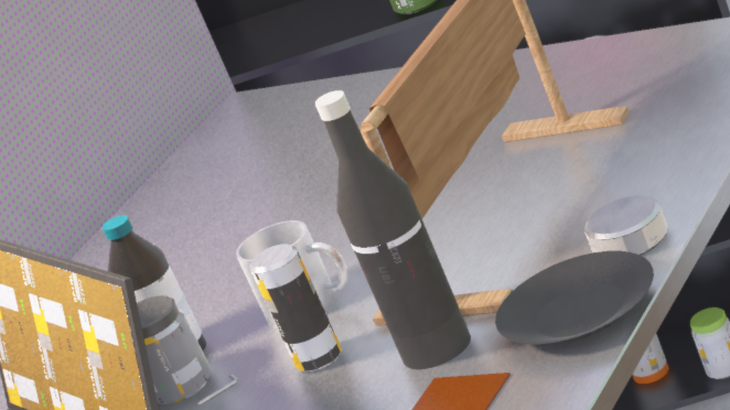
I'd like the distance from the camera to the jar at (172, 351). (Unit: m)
Around 2.4 m.
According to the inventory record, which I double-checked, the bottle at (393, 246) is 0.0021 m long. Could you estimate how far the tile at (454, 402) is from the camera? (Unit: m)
Around 2.3 m.
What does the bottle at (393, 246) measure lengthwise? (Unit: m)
Roughly 0.3 m. The 0.0021 m figure must have the wrong number or unit.
